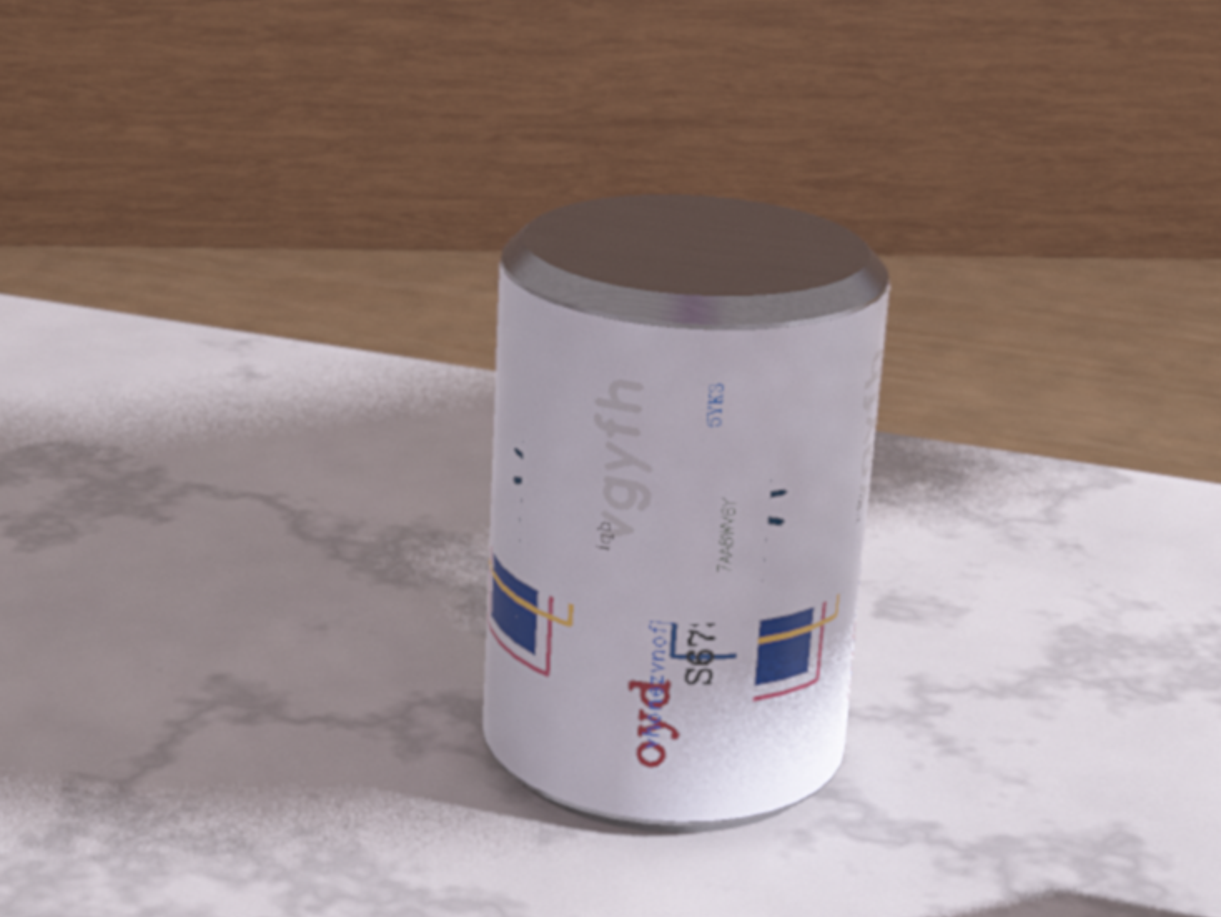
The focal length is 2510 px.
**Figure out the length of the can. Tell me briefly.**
close to 126mm

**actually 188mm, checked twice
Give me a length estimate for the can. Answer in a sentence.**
It's 188mm long.

